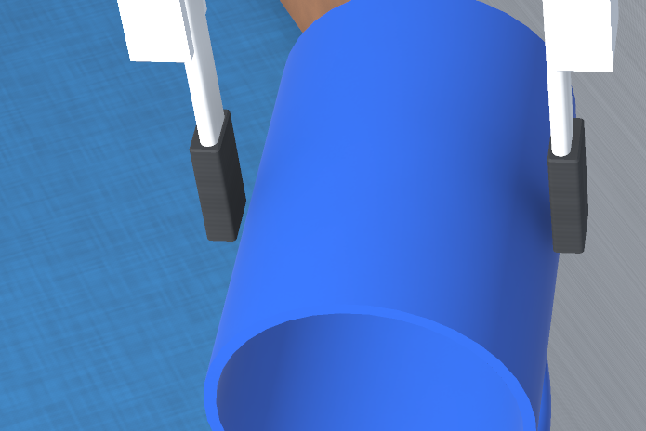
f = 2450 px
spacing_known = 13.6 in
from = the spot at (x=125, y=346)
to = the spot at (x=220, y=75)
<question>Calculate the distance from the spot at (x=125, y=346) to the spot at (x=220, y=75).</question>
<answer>13.6 in</answer>
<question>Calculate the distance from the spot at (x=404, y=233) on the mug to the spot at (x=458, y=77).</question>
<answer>2.2 in</answer>
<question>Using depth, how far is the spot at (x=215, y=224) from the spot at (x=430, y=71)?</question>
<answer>2.6 in</answer>
